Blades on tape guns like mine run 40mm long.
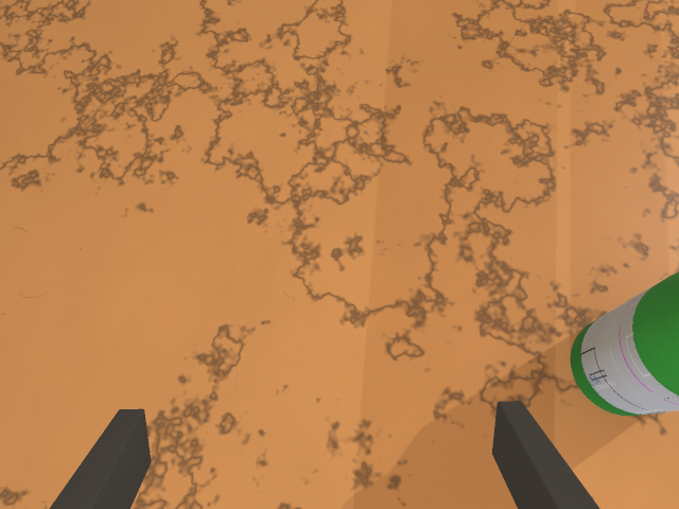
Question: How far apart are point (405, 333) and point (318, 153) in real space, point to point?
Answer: 114mm.

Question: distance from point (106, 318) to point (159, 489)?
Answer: 90mm.

